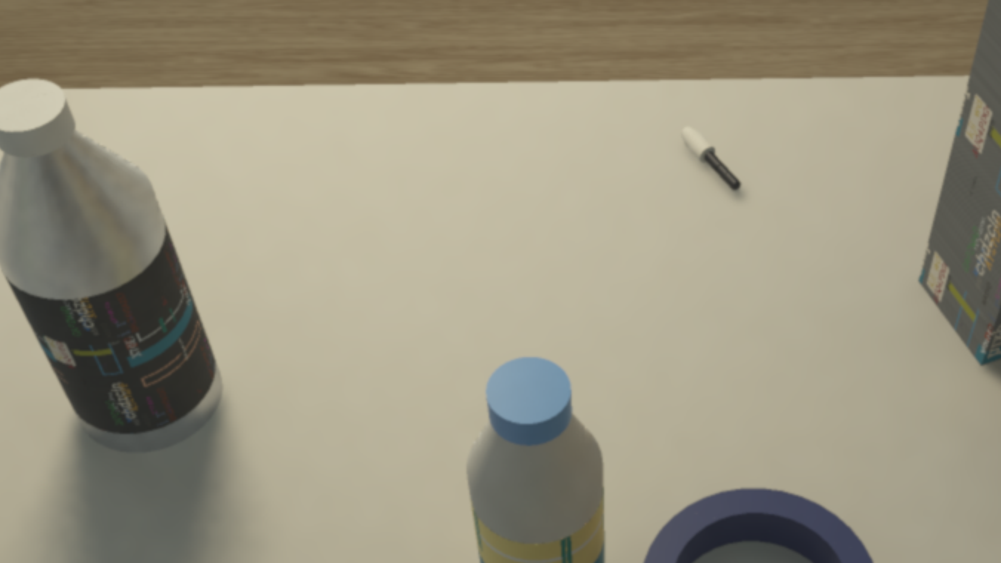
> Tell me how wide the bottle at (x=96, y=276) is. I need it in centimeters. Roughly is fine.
7
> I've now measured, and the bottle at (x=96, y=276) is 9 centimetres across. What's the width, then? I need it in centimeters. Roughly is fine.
9
